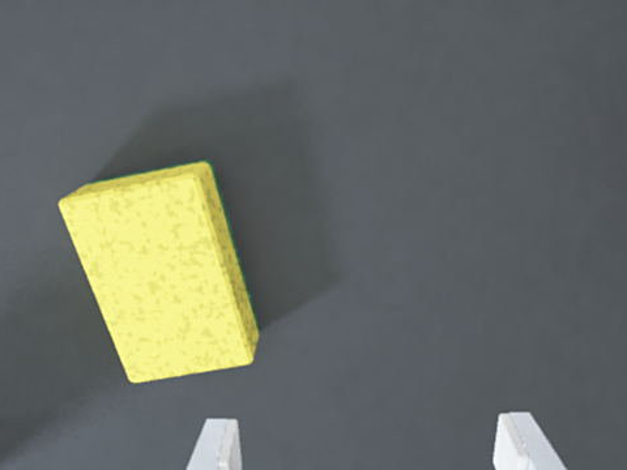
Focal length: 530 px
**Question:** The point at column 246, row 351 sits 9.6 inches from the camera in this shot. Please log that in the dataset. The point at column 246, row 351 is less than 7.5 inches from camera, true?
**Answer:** No.

